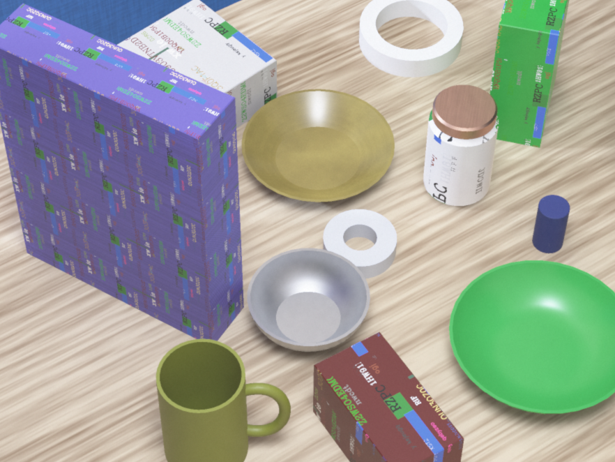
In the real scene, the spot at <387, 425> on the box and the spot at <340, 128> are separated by 0.4 m, point to point.
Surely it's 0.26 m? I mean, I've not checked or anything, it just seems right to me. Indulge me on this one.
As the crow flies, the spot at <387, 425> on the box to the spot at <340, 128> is 0.4 m.
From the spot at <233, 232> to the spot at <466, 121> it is 0.25 m.
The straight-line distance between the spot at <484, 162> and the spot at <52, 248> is 0.41 m.
